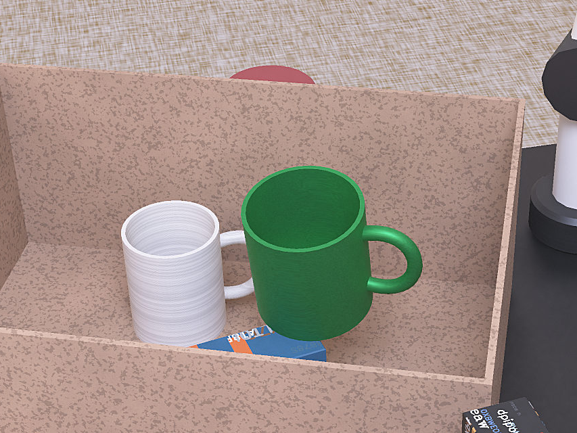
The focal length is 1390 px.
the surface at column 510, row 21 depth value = 132.8 inches
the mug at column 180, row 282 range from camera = 39 inches
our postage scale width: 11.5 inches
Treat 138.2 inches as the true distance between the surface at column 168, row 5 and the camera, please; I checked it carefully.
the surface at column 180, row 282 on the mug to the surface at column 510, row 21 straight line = 99 inches
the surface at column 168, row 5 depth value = 138.2 inches
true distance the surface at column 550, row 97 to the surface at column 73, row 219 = 15.4 inches
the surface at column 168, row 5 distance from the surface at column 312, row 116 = 100.5 inches
